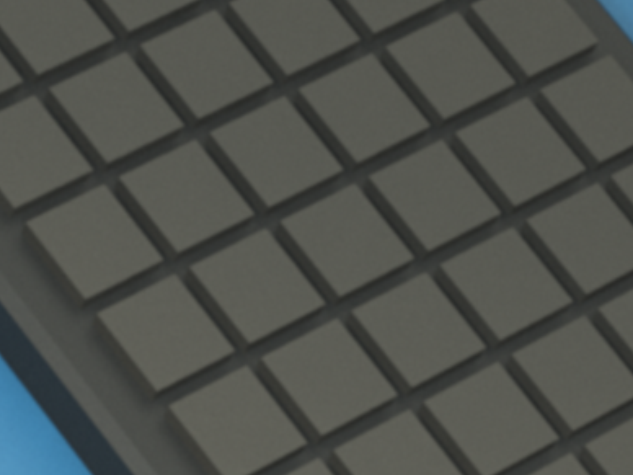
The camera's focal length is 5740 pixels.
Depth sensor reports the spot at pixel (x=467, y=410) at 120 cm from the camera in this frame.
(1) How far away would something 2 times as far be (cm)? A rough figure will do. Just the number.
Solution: 240
